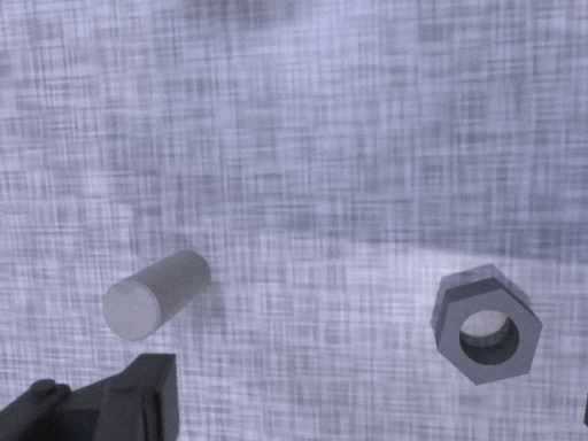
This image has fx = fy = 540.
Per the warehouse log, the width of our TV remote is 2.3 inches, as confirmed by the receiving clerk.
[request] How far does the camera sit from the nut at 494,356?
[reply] 7.8 inches.
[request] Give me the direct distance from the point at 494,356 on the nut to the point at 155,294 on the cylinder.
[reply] 4.9 inches.
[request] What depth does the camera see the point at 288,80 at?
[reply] 8.1 inches.
